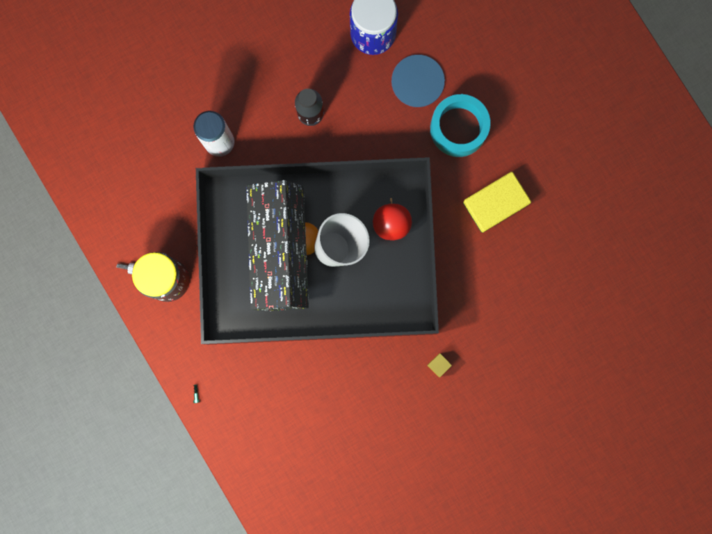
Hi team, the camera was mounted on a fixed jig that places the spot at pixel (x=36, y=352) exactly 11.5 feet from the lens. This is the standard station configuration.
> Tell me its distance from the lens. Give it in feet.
11.5
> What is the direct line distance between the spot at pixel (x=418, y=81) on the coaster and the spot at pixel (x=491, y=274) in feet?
1.6
